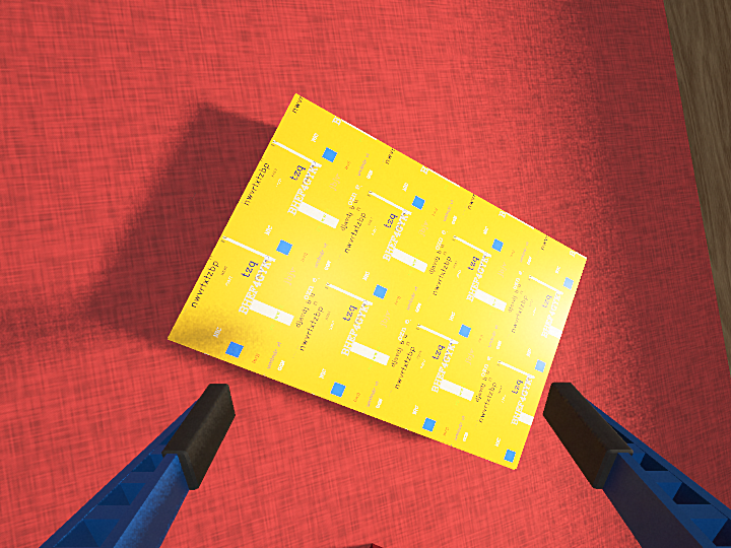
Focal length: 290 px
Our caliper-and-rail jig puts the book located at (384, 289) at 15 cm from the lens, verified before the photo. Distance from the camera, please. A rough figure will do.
15 cm
